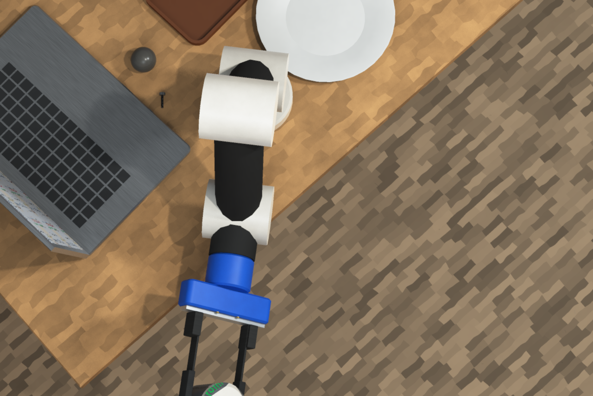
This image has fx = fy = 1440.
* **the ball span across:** 0.04 meters
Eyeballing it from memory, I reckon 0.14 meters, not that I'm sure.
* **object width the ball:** 0.04 meters
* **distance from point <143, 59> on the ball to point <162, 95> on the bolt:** 0.06 meters
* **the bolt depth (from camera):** 2.23 meters
